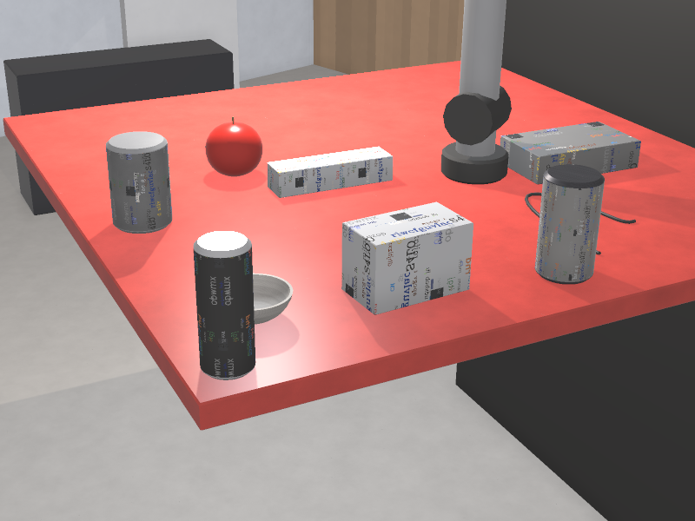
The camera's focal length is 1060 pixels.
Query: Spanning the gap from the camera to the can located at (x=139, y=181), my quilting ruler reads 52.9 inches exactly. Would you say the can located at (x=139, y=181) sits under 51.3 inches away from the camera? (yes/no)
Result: no
